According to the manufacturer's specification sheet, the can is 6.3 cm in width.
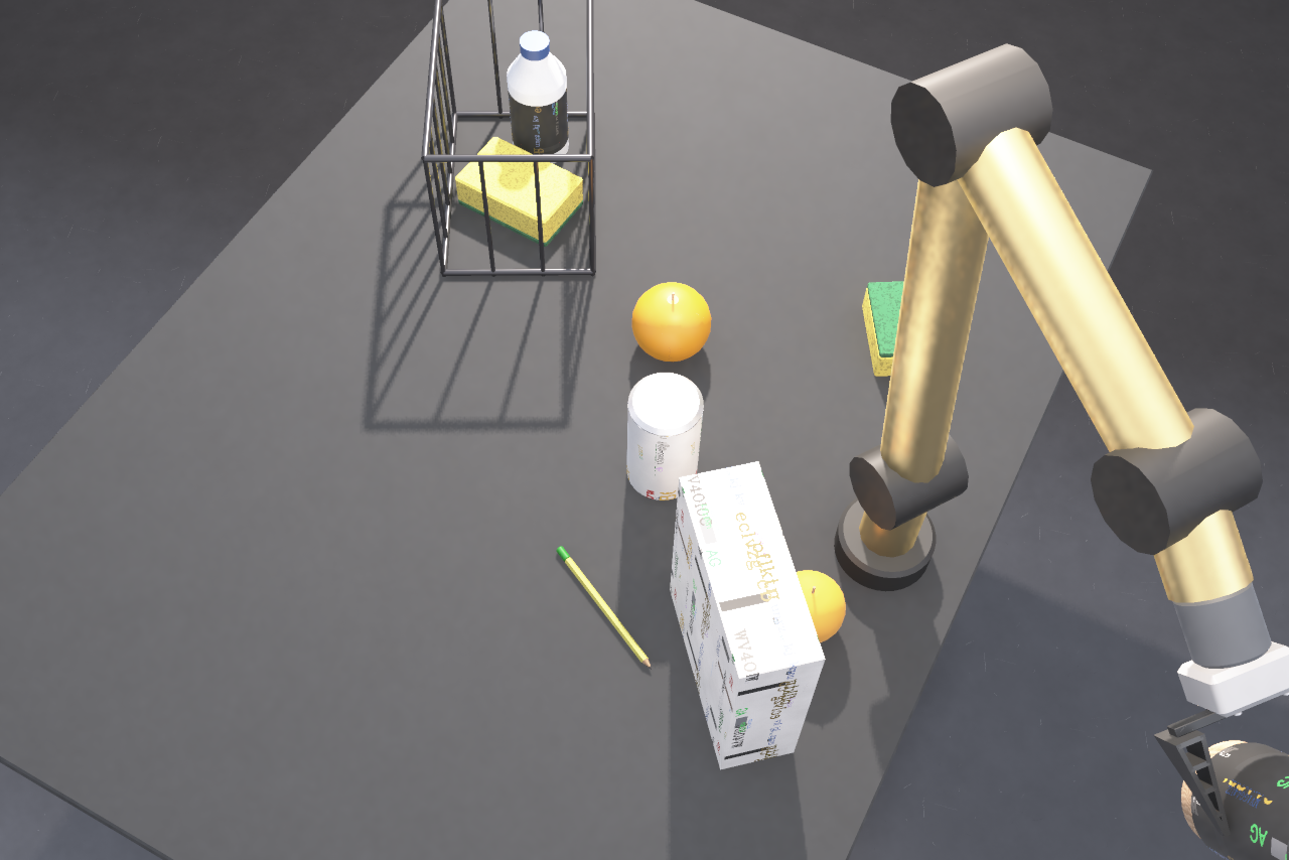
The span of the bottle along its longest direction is 13.4 cm.
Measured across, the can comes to 6.3 cm.
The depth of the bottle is 139.9 cm.
